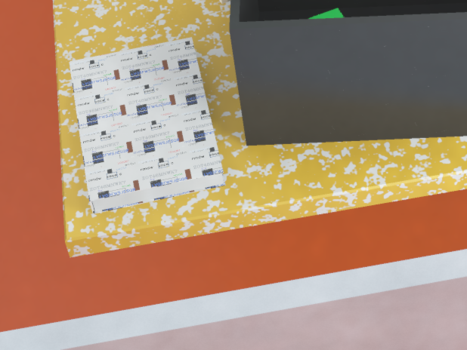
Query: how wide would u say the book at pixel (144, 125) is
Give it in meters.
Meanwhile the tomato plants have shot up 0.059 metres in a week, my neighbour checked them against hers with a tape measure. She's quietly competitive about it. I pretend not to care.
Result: 0.13
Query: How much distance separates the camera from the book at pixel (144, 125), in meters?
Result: 1.4
